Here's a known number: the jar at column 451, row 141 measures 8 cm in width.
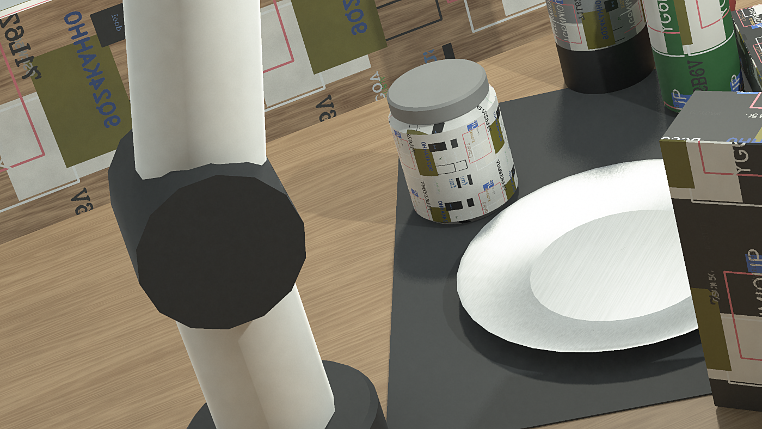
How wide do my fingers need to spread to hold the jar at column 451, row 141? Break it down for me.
Real span ≈ 8.0 cm (your figure)
No estimate is needed, so the answer is 8.0 cm.
